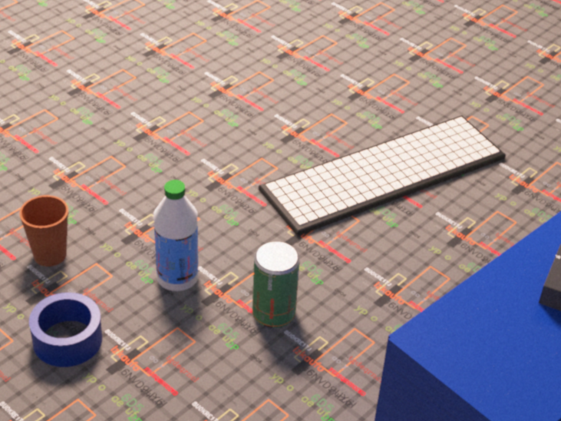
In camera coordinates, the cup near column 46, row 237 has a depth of 5.3 feet.
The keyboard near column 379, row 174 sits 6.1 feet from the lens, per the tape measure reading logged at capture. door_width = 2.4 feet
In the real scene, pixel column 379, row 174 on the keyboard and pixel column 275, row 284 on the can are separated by 1.3 feet, point to point.
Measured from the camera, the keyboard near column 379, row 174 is 6.1 feet away.
